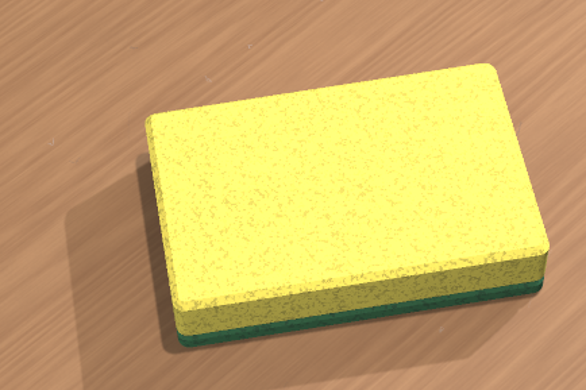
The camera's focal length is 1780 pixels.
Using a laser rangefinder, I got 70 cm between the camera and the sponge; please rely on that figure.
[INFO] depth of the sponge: 70 cm
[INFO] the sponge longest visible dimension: 15 cm
